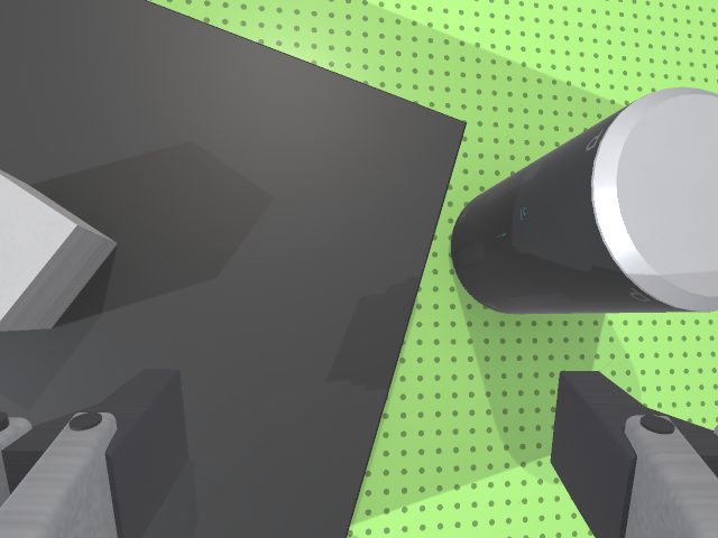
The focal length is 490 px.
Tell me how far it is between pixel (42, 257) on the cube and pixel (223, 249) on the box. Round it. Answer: 5 centimeters.
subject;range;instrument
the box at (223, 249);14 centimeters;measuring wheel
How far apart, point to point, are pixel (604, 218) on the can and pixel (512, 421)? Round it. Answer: 15 centimeters.
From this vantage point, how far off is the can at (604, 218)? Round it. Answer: 14 centimeters.
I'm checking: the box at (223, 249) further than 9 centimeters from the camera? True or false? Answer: True.
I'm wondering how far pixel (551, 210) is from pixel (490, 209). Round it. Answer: 5 centimeters.
